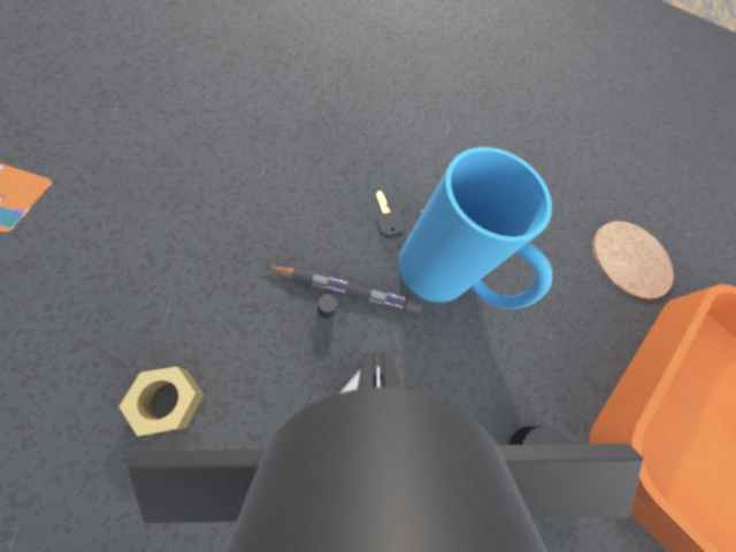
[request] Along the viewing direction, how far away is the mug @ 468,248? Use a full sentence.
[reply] The mug @ 468,248 is at a depth of 21 centimeters.
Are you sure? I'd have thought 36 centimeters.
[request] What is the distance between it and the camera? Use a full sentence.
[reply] The mug @ 468,248 is at a depth of 21 centimeters.
